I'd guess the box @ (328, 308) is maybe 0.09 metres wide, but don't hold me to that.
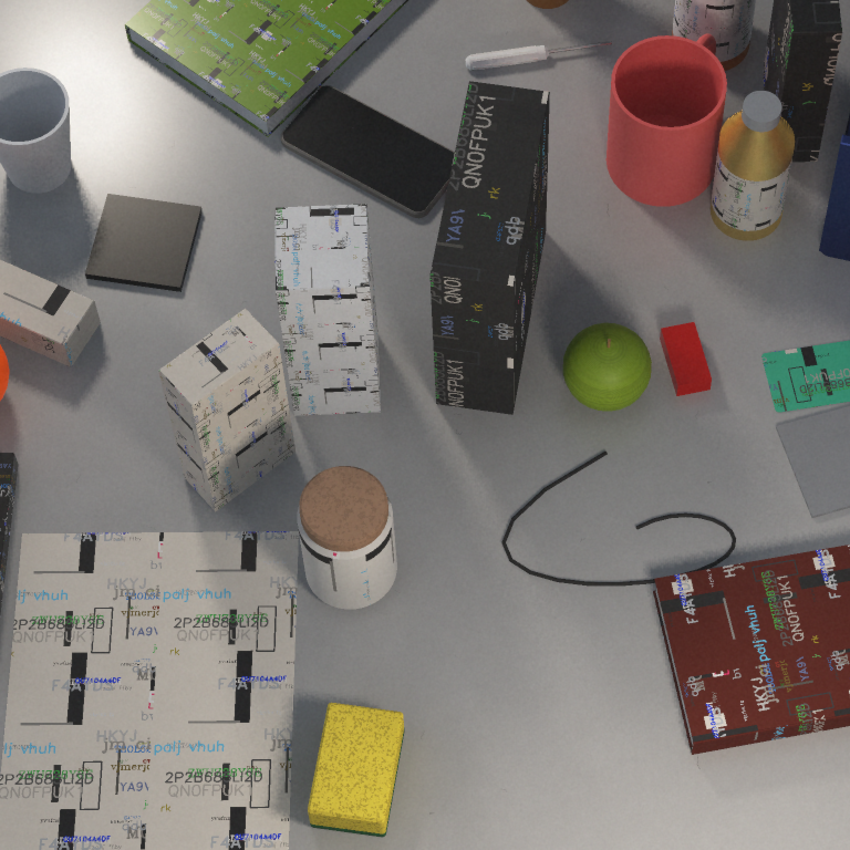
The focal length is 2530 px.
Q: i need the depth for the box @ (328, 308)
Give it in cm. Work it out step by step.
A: Actual size ≈ 7.1 cm
Endpoints: (278, 313), (375, 305)
Size in the image = √((375 − 278)² + (313 − 305)²) = 97 px
Distance = focal length × actual size ÷ size in the image = 2530 × 7.1 ÷ 97 = 185.2 cm
